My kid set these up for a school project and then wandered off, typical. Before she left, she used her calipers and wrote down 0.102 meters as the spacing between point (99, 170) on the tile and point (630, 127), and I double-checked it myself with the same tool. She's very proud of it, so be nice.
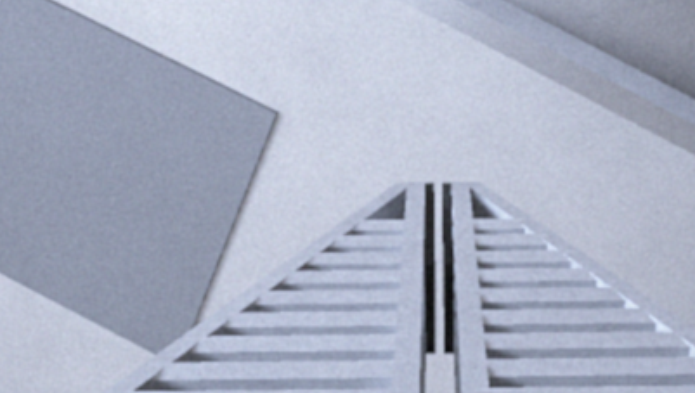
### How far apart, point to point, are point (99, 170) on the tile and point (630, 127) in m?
The 3D distance between point (99, 170) on the tile and point (630, 127) comes to 0.102 meters.

